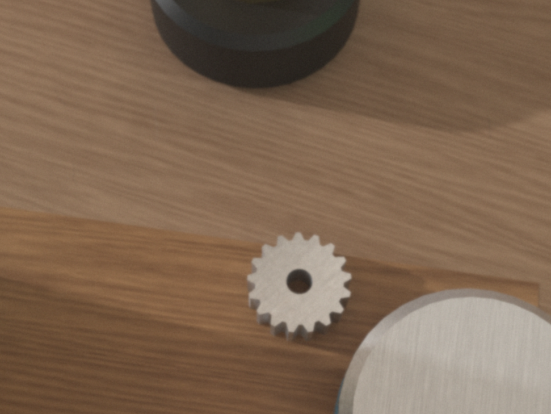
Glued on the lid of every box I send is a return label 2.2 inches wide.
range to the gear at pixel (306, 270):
12.6 inches
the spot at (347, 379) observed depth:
11.3 inches
